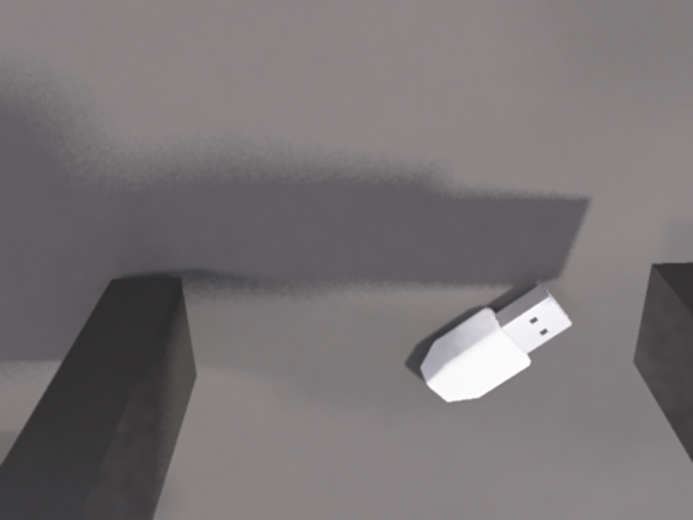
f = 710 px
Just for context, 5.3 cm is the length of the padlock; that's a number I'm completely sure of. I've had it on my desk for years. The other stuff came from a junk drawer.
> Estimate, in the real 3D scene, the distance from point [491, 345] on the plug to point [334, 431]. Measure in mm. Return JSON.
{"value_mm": 45}
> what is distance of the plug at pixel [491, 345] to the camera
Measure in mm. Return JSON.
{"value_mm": 146}
